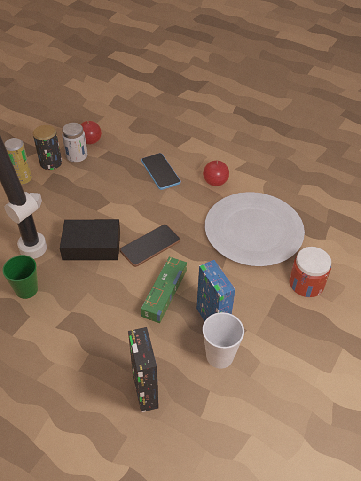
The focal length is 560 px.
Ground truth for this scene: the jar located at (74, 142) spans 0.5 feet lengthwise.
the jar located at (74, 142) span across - 0.3 feet.
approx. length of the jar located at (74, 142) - 0.5 feet.
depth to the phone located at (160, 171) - 7.1 feet.
